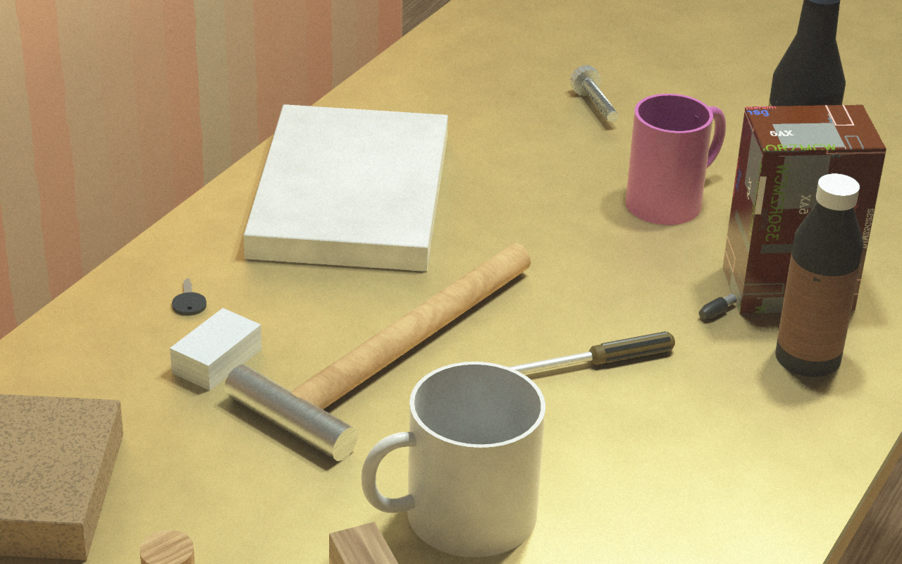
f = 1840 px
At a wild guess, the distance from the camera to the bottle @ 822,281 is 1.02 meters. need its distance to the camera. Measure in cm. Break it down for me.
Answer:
Real size: about 5.1 cm
Opposite edges: (789, 268), (856, 281)
Size in the image = sqrt((856 - 789)^2 + (281 - 268)^2) = 68 px
Distance from the camera = focal length * real size / size in the image = 1840 * 5.1 / 68 = 138.0 cm
